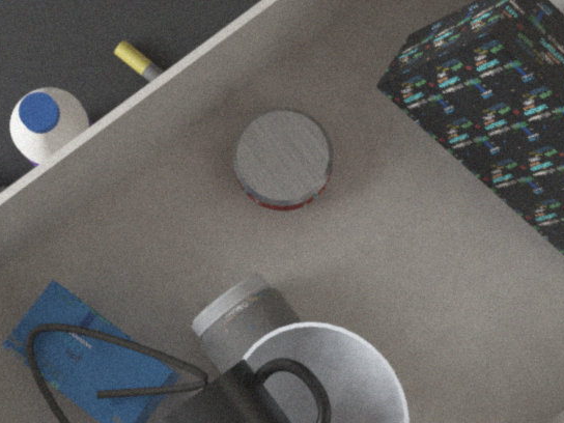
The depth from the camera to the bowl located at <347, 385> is 1.087 meters.
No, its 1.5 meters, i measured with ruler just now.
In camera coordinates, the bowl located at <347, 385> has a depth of 1.5 meters.
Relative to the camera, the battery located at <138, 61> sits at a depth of 1.689 meters.
